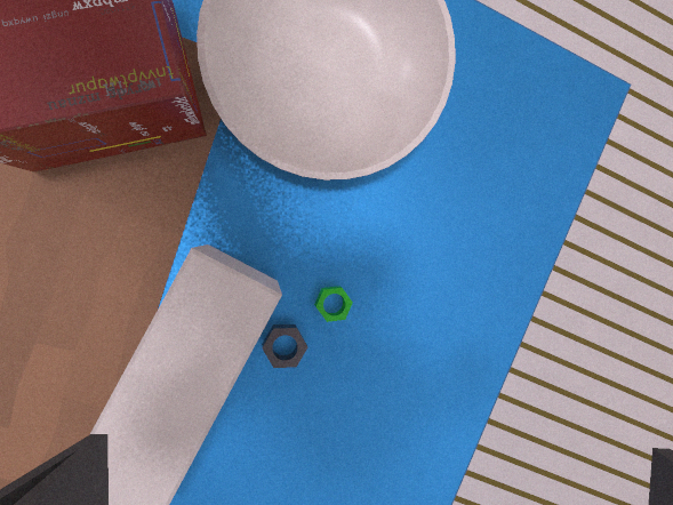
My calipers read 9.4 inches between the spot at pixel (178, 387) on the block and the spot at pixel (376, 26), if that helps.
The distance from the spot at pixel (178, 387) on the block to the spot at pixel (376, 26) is 9.4 inches.
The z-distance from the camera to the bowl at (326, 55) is 12.1 inches.
